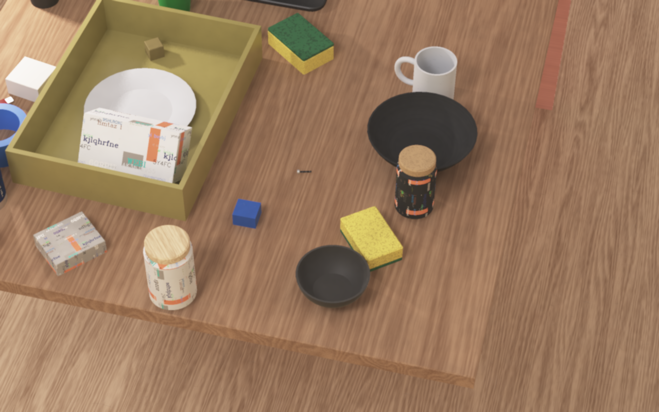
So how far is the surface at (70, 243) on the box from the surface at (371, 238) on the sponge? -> about 0.47 metres
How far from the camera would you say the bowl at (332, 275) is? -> about 2.19 metres
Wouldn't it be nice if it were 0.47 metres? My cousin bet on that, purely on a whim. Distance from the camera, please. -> about 2.19 metres
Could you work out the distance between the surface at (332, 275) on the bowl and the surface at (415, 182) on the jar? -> about 0.19 metres
